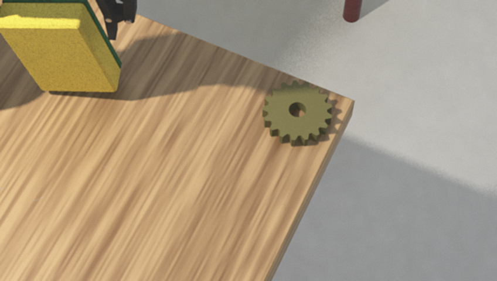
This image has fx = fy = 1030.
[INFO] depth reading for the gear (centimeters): 86.2
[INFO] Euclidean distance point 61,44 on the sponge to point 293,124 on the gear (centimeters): 20.3
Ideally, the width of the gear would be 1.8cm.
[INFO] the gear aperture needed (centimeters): 5.8
